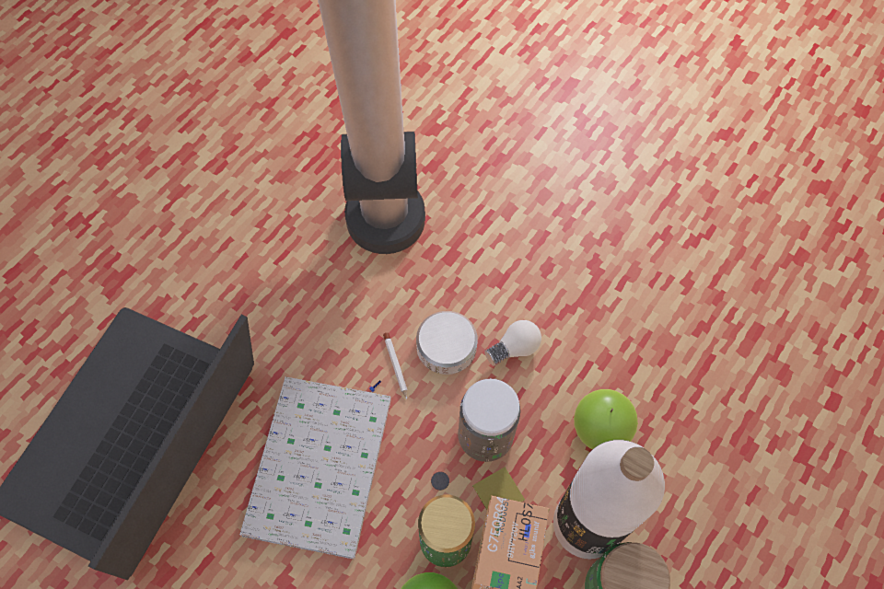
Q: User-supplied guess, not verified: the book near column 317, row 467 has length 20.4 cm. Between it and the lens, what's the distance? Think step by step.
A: True size ~ 21.6 cm
Edge pixels: (297, 547), (334, 385)
Size in pixels = sqrt((334 - 297)**2 + (547 - 385)**2) = 166 px
Focal length ~ 850 px
Depth = focal length * true size / size in pixels = 850 * 21.6 / 166 = 110.6 cm
